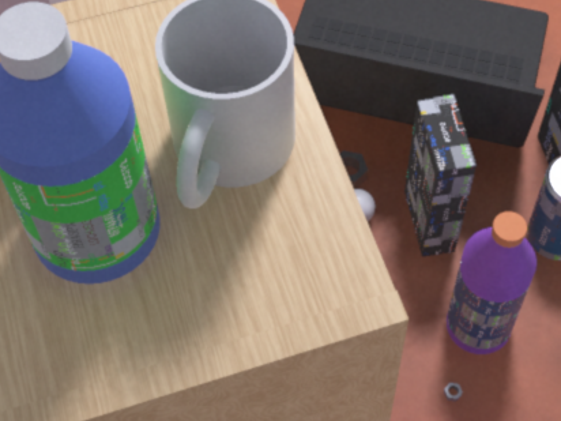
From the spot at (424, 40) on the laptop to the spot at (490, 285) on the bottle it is 43 centimeters.
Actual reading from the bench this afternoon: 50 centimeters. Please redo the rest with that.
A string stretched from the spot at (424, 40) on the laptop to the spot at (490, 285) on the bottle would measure 50 centimeters.
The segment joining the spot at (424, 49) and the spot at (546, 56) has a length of 18 centimeters.
